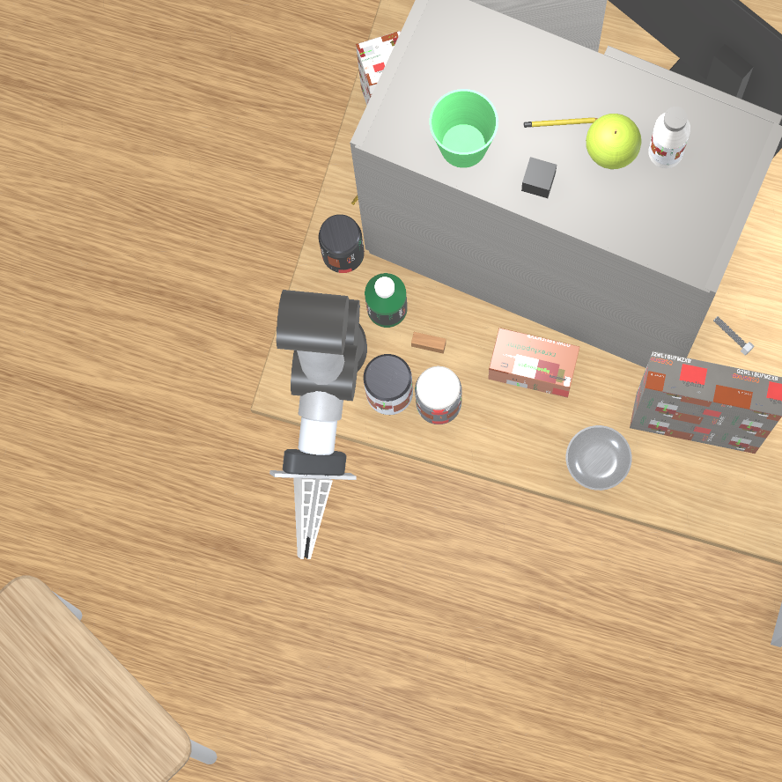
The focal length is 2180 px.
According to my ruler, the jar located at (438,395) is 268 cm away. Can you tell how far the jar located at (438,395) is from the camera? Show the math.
Distance = 268.0 cm, as given
There's nothing to calculate: the depth is 268.0 cm.
